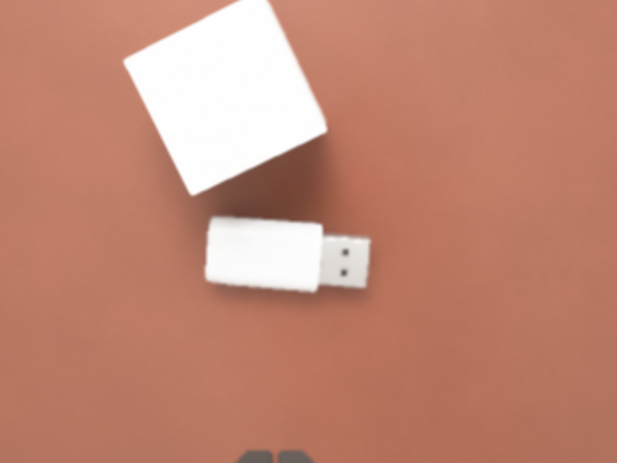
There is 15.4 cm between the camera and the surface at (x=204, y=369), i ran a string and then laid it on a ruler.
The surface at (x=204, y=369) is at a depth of 15.4 cm.
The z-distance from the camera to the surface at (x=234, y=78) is 11.8 cm.
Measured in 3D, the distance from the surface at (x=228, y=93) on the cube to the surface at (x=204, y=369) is 6.1 cm.
